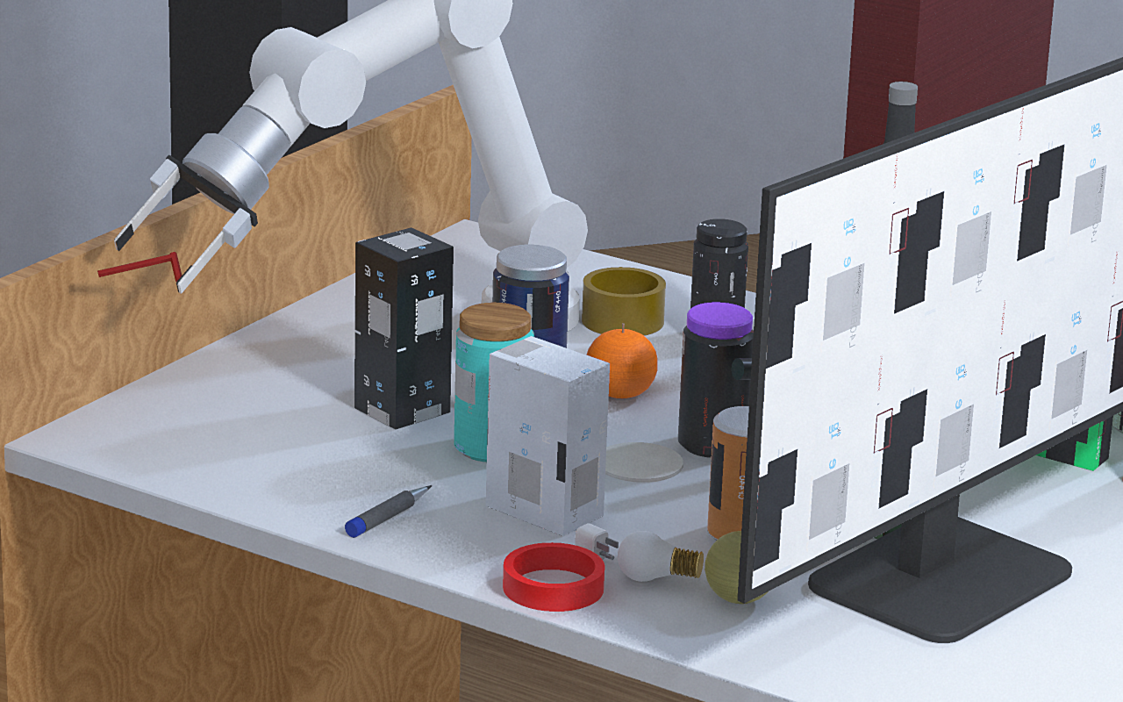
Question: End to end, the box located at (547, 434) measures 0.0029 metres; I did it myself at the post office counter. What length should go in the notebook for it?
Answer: Roughly 0.18 metres. The 0.0029 metres figure must have the wrong number or unit.

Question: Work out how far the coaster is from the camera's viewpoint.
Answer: 3.1 metres

